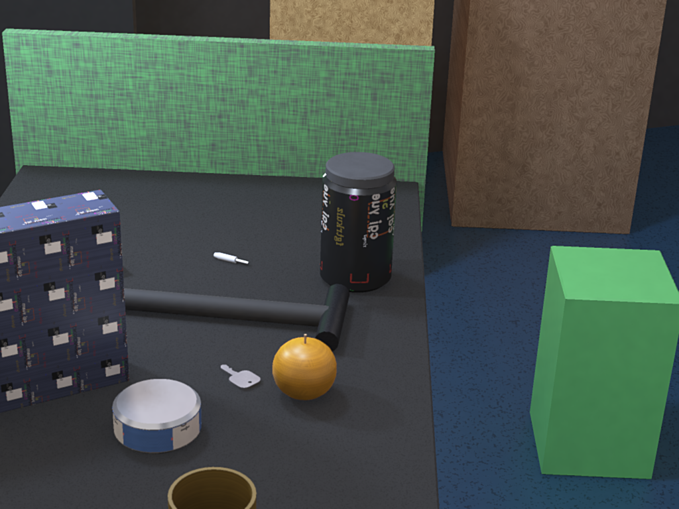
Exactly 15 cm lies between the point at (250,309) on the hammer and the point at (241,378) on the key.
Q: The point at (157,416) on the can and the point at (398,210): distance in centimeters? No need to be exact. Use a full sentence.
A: From the point at (157,416) on the can to the point at (398,210) it is 77 cm.
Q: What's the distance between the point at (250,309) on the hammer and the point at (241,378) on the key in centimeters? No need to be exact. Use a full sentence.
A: In the real scene, the point at (250,309) on the hammer and the point at (241,378) on the key are separated by 15 cm, point to point.
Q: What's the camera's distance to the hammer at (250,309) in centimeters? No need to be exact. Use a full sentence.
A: Along the camera's viewing axis, the hammer at (250,309) is 170 cm out.
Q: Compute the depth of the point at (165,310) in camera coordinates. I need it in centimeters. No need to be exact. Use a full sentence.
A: The point at (165,310) has a depth from the camera of 171 cm.
